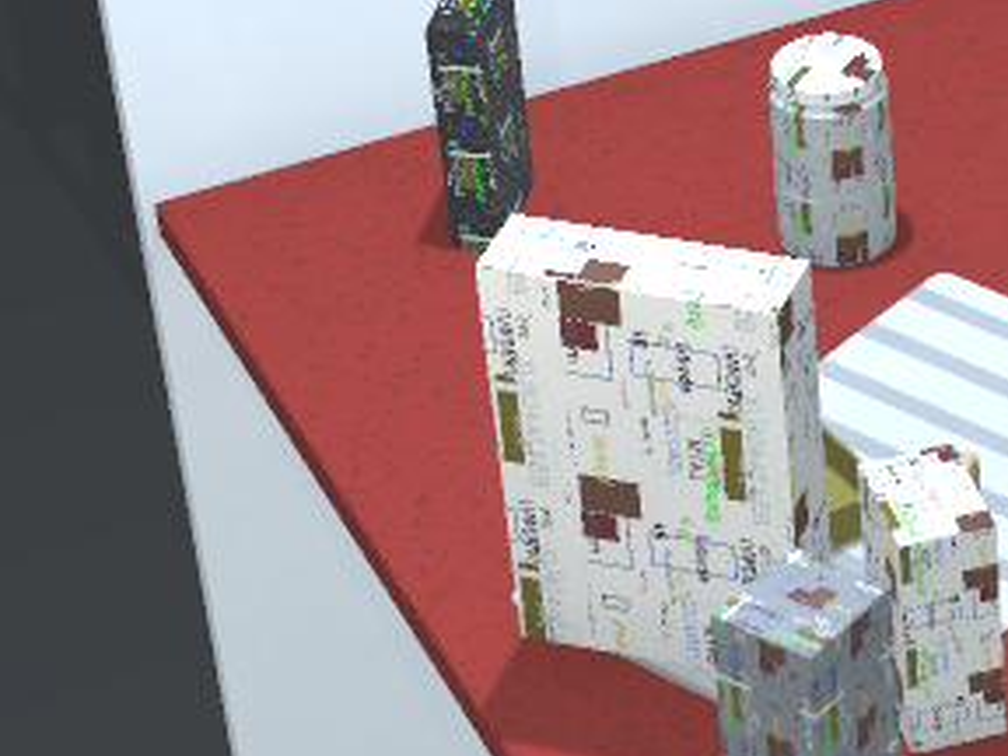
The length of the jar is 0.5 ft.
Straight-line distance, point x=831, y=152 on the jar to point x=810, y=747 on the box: 2.2 ft.
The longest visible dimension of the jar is 0.5 ft.
